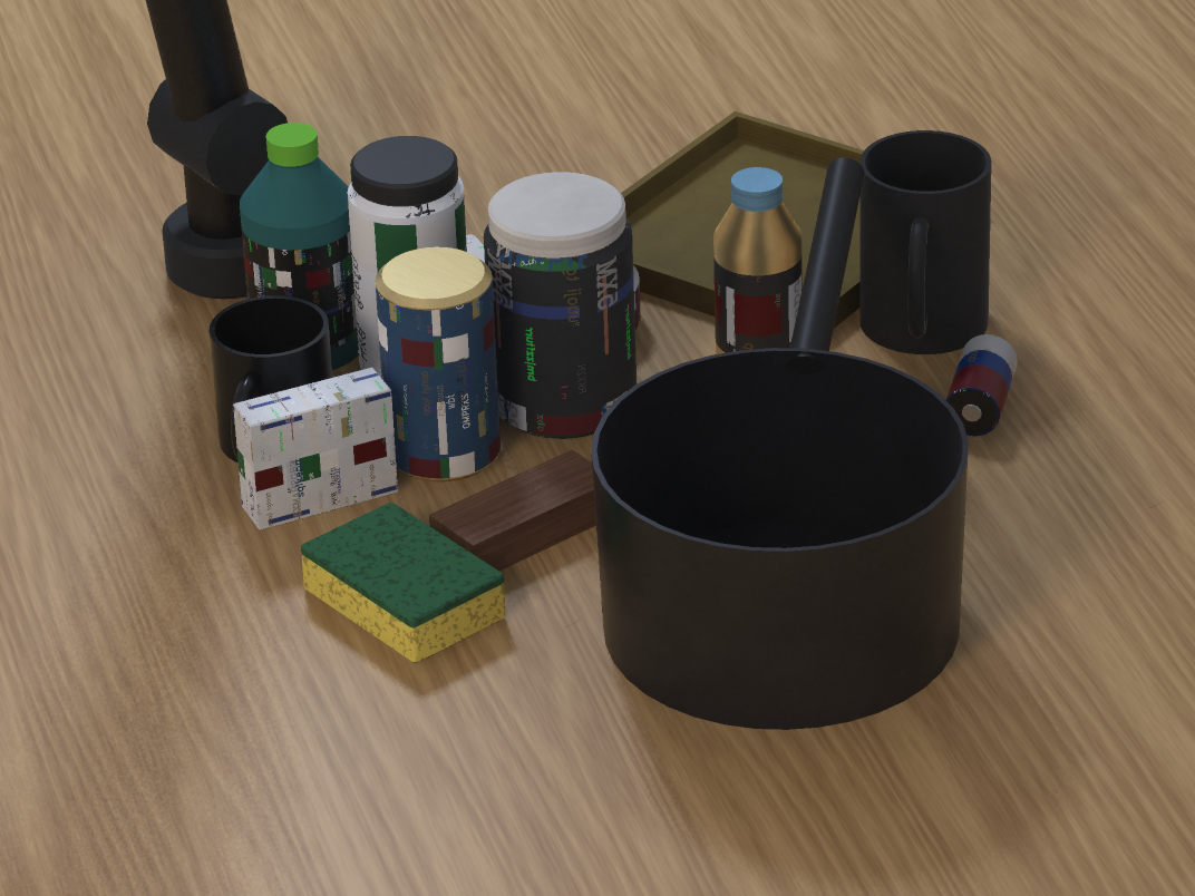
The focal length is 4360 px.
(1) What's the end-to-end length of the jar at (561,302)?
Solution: Approximately 15 centimeters.
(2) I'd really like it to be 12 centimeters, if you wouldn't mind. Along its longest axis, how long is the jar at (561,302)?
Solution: About 15 centimeters, I think.
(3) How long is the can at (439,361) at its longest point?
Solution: I'd say 13 centimeters.
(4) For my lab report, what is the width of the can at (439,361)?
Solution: It's about 6 centimeters across.
